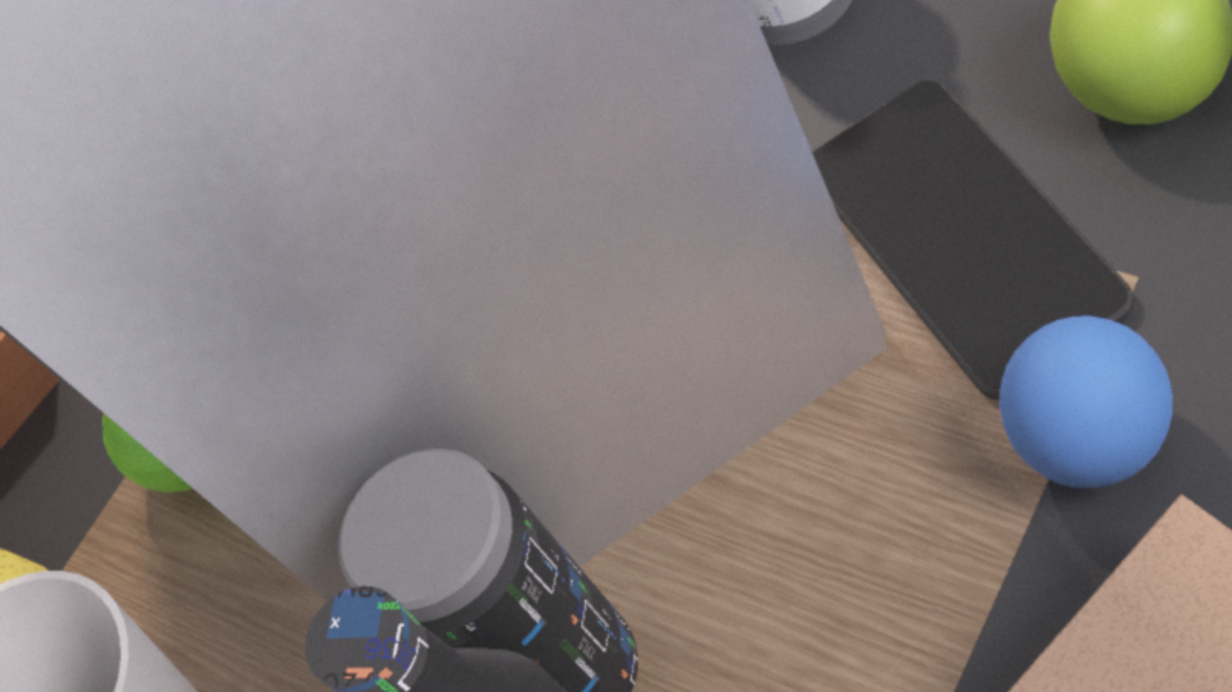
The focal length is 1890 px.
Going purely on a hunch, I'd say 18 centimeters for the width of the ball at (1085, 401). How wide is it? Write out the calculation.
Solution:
Depth ~ 72.3 cm
Endpoints: (1000, 402), (1171, 402)
Span in pixels = 1171 - 1000 = 171 px
Real span = depth * span in pixels / focal length = 72.3 * 171 / 1890 = 6.5 cm
